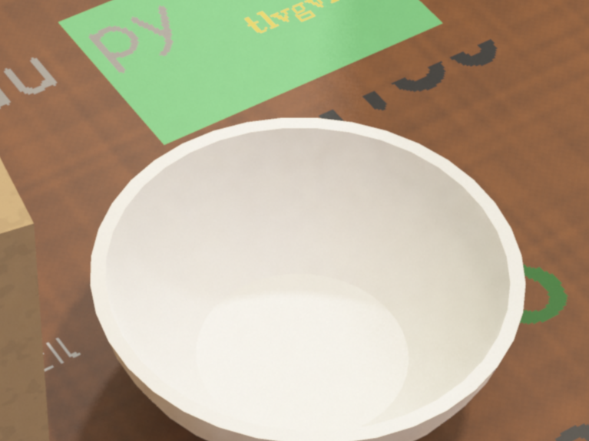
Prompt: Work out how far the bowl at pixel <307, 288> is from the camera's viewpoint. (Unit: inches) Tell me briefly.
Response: Along the camera's viewing axis, the bowl at pixel <307, 288> is 18.7 in out.

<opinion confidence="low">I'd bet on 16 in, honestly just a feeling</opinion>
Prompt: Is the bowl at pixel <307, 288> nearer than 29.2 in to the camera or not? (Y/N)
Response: Y.

